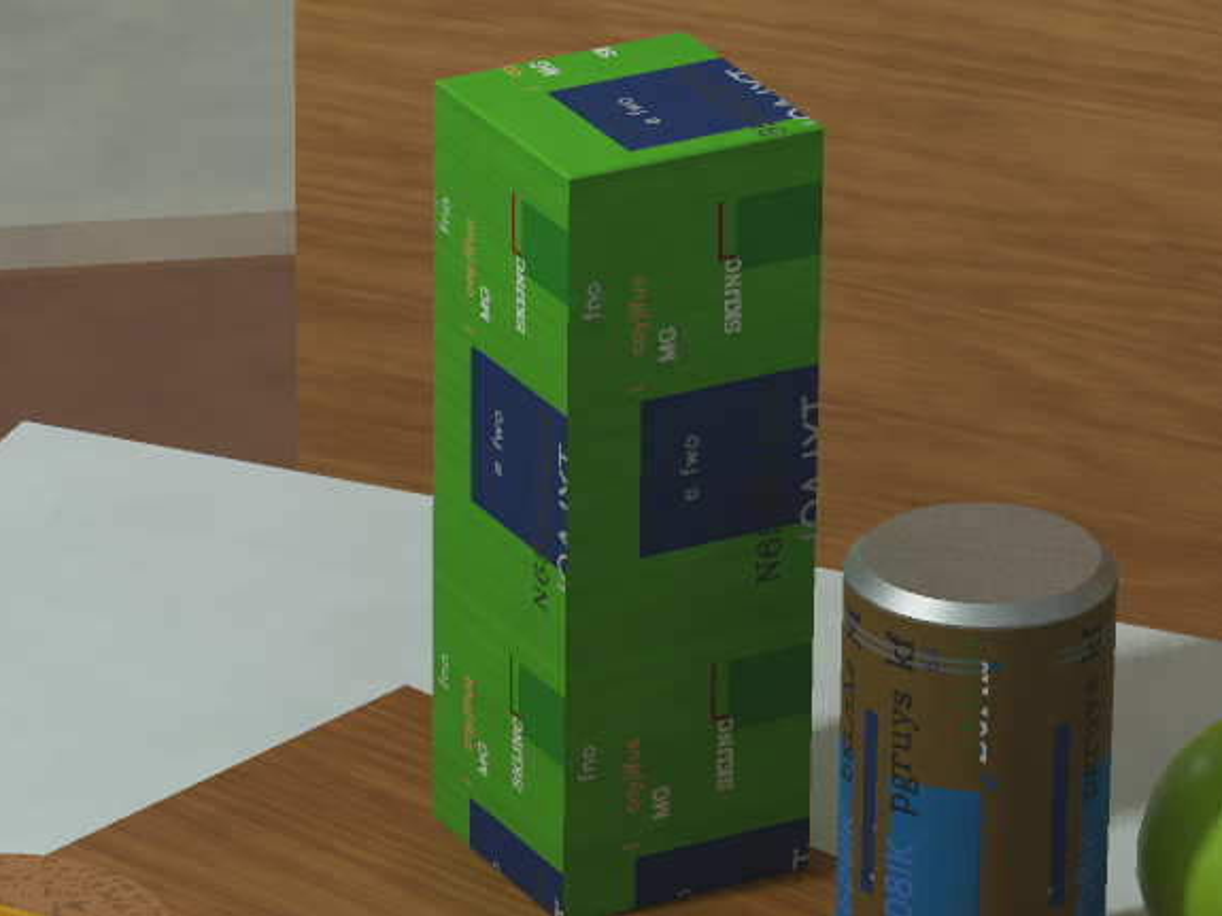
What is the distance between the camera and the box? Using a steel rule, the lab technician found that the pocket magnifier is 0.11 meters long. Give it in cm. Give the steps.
Real size ≈ 21.6 cm
Edges: (626, 910), (629, 43)
Size in pixels = sqrt((629 - 626)^2 + (910 - 43)^2) = 867 px
Focal length ≈ 10140 px
Distance from the camera = focal length * real size / size in pixels = 10140 * 21.6 / 867 = 252.6 cm
